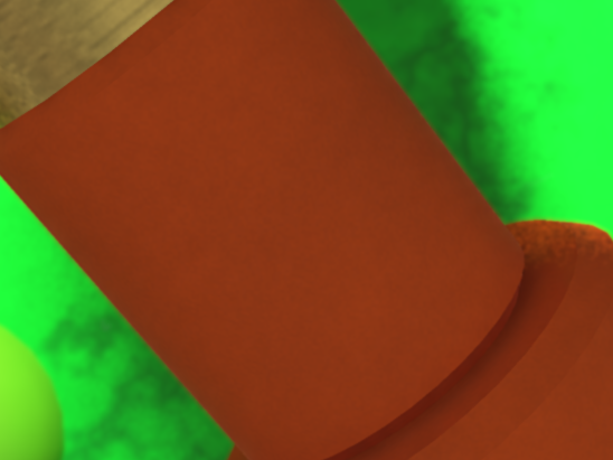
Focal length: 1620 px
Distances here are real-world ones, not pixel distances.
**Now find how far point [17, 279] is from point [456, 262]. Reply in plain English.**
About 0.243 metres apart.

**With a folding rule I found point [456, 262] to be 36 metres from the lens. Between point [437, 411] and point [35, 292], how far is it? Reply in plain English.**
About 0.241 metres apart.

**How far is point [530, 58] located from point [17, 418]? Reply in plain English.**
About 0.173 metres.

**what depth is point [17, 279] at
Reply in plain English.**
The depth is 0.453 metres.

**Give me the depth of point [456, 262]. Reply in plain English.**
About 0.231 metres, going by the photo. Is 36 metres a typo?

